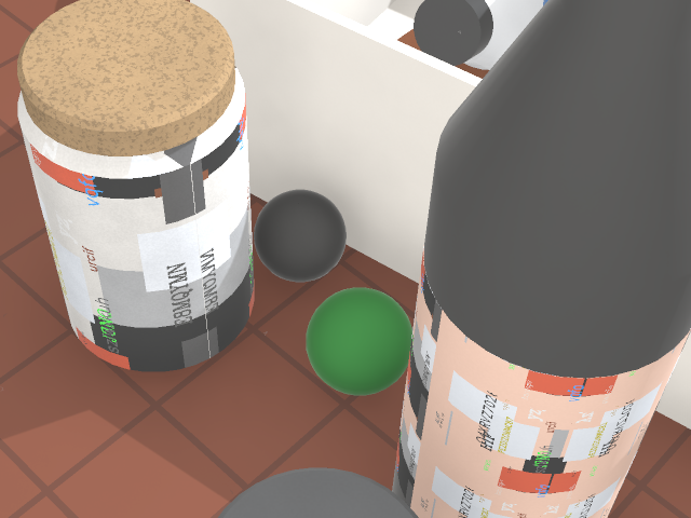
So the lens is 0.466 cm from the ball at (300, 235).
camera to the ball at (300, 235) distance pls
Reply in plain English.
That 0.466 cm doesn't fit this picture. I'd estimate 0.466 m.
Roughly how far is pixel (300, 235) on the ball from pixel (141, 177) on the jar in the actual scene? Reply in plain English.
Looks like 0.108 m.
